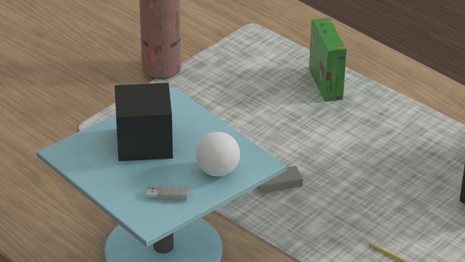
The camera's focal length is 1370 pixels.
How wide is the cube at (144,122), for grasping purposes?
0.06 metres
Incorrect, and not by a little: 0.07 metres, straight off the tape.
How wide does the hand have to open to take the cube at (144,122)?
0.07 metres
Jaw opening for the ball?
0.06 metres
